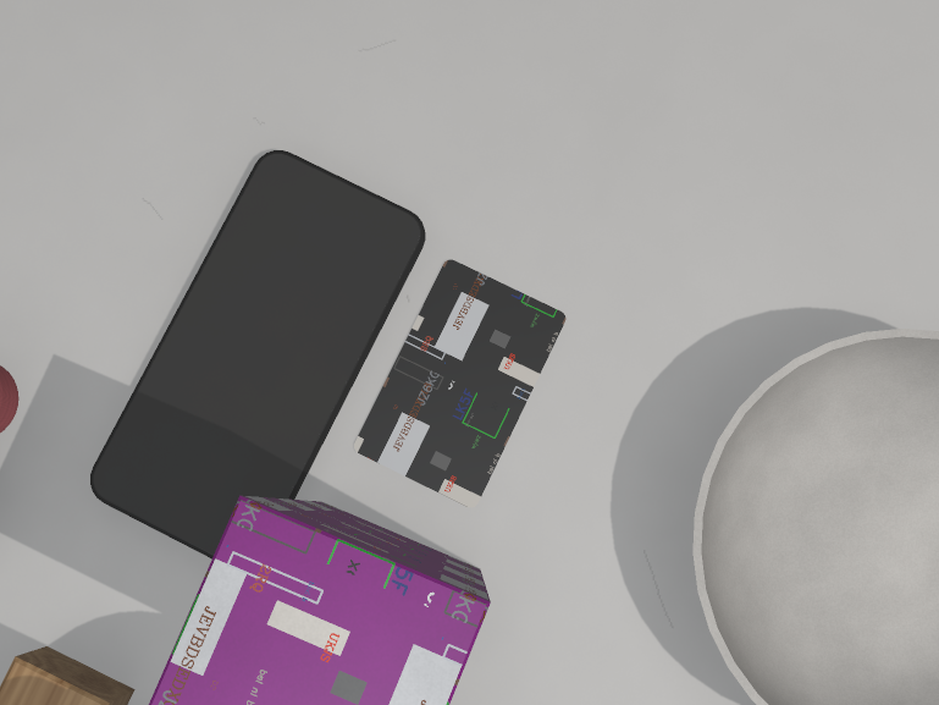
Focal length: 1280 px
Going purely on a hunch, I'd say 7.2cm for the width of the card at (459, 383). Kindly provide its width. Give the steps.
Depth: about 50.7 cm
Edge pixels: (400, 352), (521, 412)
Apparent size = sqrt((521 - 400)^2 + (412 - 352)^2) = 135 px
Actual size = depth * apparent size / focal length = 50.7 * 135 / 1280 = 5.3 cm
